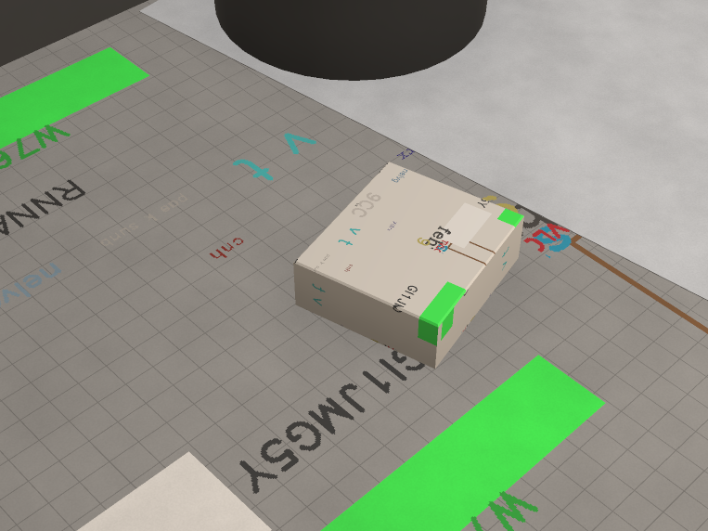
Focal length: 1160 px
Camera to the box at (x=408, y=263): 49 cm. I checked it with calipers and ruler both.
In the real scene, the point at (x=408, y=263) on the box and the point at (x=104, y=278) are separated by 13.8 cm, point to point.
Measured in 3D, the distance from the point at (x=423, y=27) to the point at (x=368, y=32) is 3 cm.
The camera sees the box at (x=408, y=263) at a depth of 49 cm.
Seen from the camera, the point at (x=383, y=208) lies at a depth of 51.5 cm.
